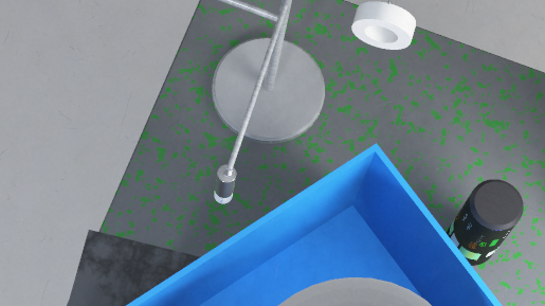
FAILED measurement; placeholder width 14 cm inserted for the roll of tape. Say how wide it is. ~6 cm
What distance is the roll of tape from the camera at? ~139 cm
